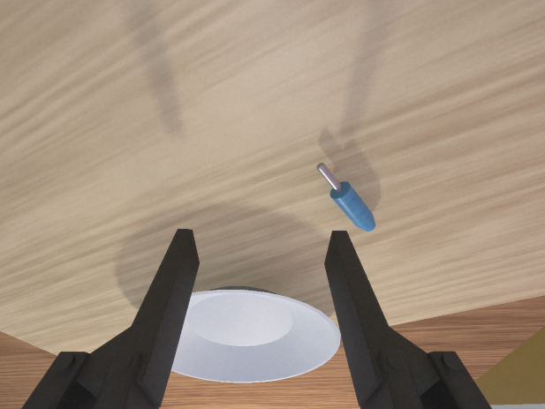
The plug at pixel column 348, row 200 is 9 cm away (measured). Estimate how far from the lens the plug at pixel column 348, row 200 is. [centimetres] 9 cm.
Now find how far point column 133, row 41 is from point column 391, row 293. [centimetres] 15.9 cm.
